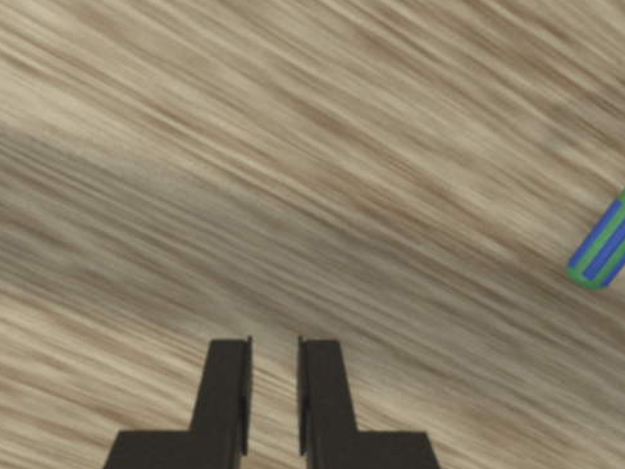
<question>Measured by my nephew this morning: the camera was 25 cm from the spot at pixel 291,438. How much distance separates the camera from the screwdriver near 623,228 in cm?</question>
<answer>about 19 cm</answer>
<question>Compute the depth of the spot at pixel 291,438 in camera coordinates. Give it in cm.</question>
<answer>25 cm</answer>
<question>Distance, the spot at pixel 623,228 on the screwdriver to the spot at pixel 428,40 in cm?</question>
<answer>about 11 cm</answer>
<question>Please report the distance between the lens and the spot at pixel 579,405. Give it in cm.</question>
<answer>about 25 cm</answer>
